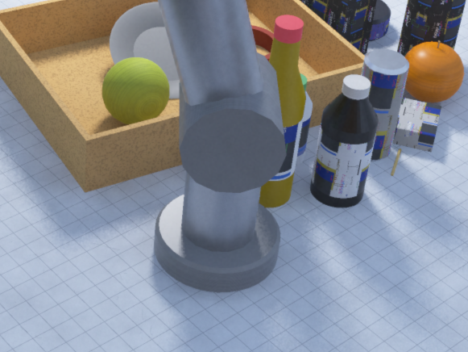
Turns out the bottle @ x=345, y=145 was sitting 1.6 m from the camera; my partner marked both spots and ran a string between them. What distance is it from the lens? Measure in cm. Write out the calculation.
Distance from the camera = 160.0 cm, as given
No estimate is needed, so the answer is 160.0 cm.
